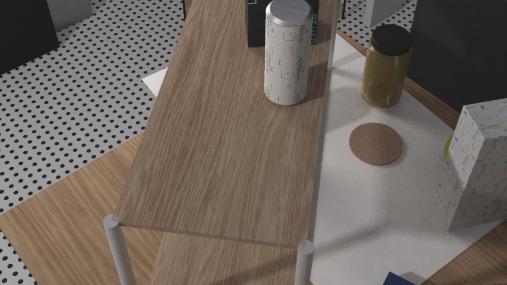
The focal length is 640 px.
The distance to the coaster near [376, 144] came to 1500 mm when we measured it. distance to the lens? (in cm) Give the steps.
Depth = 150.0 cm (as stated)
No estimate is needed, so the answer is 150.0 cm.
